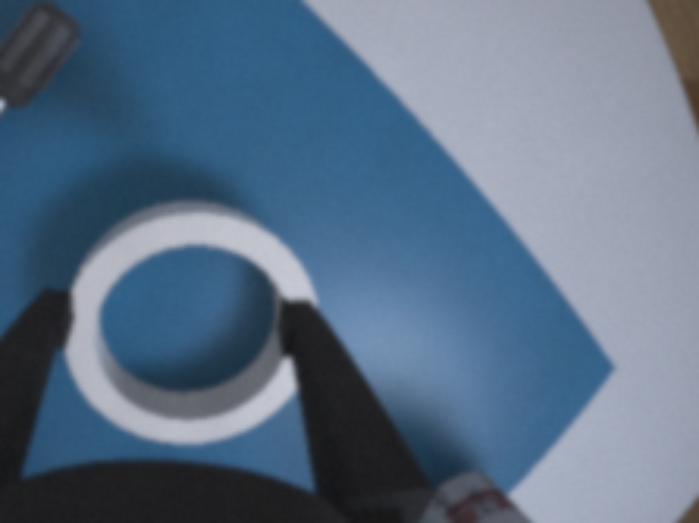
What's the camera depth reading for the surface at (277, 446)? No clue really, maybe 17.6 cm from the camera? 26.5 cm.
